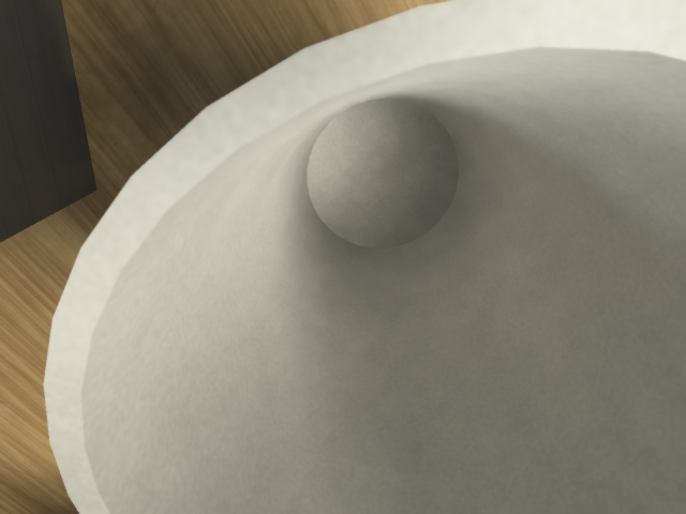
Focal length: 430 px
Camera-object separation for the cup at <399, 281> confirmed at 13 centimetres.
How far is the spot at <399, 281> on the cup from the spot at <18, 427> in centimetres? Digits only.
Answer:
18.4
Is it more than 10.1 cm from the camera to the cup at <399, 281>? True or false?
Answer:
True
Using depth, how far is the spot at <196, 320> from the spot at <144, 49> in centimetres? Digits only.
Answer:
10.3
